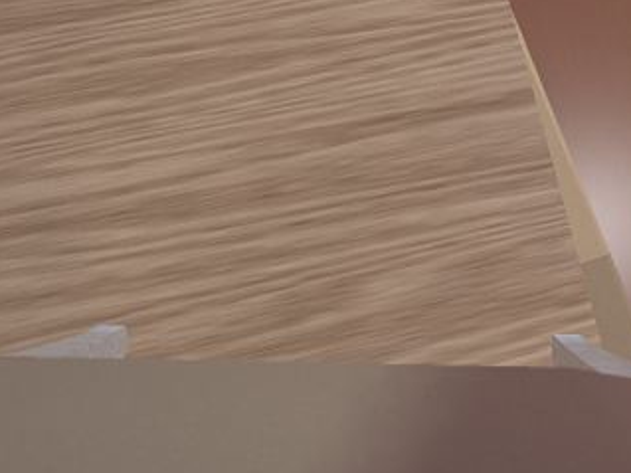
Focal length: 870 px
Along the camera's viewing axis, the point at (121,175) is 8.4 in out.
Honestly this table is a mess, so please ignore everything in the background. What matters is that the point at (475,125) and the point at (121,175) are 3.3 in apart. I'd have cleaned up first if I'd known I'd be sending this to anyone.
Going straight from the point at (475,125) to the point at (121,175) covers 3.3 in.
